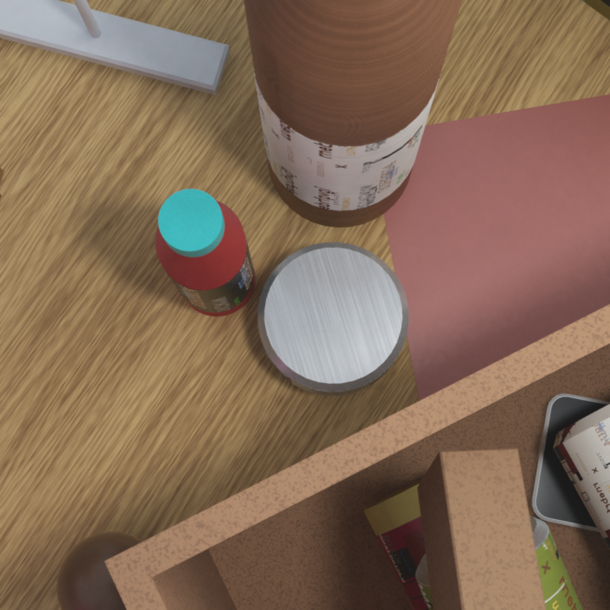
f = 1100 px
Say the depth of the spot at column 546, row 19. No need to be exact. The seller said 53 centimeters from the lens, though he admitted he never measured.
About 68 centimeters
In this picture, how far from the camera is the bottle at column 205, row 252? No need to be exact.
About 52 centimeters
